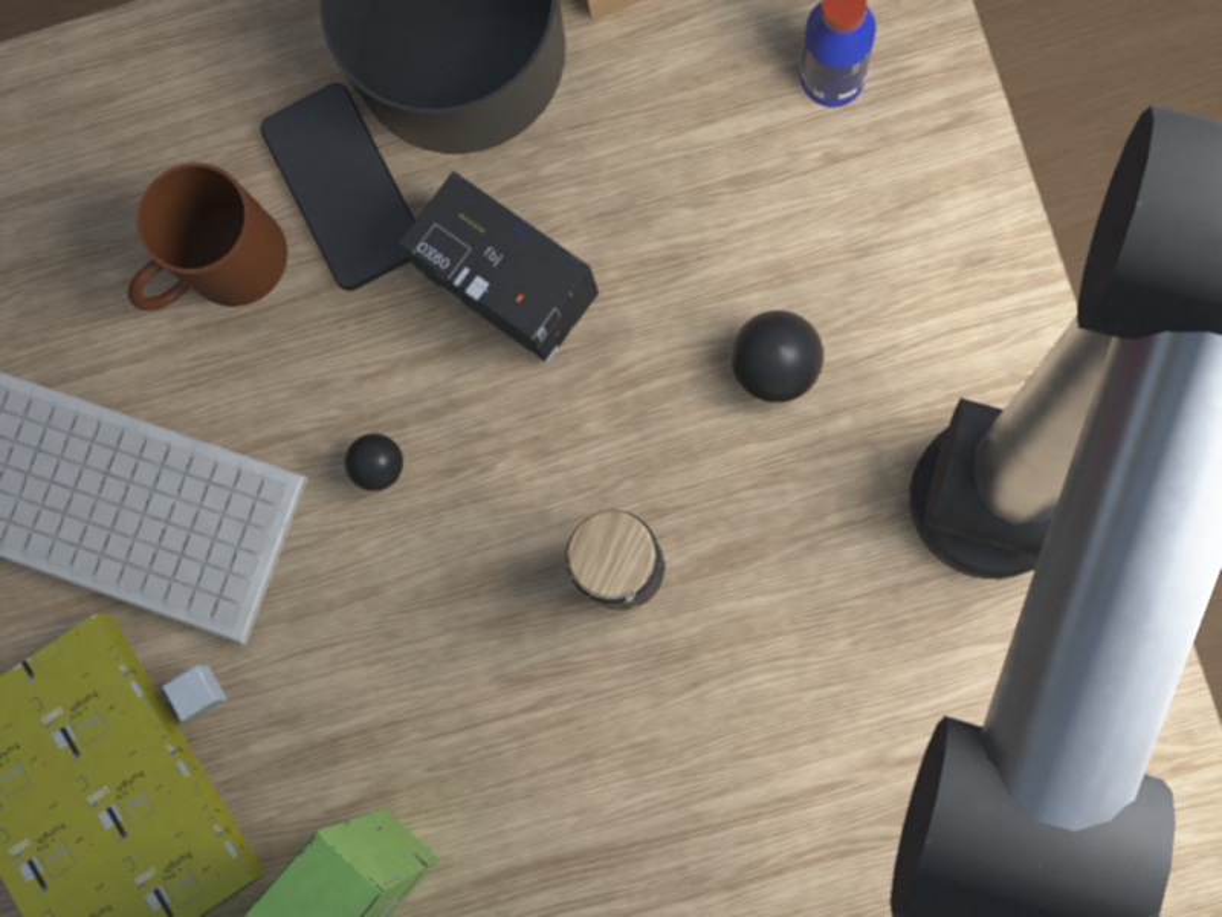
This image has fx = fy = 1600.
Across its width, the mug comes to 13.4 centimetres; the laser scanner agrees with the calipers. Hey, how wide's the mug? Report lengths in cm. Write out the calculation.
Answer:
Actual span = 13.4 cm (from the question)
There's nothing to calculate: the width is 13.4 cm.
